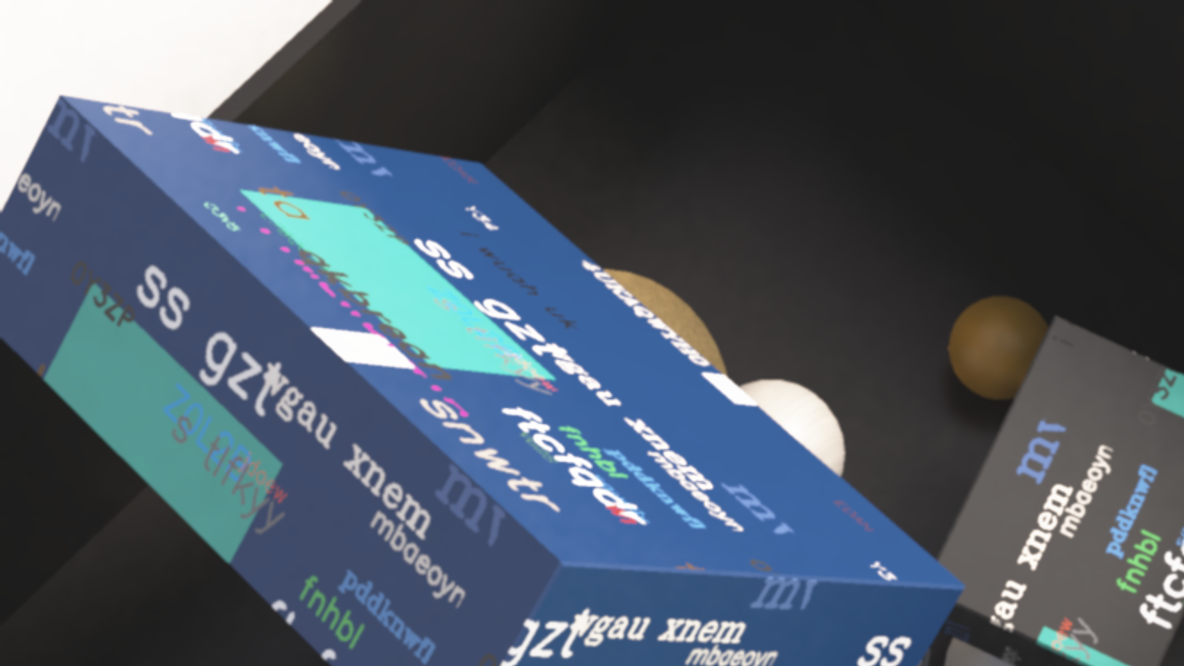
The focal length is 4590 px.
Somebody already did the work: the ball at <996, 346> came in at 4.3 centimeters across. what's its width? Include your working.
True size ≈ 4.3 cm, as given
No estimate is needed, so the answer is 4.3 cm.
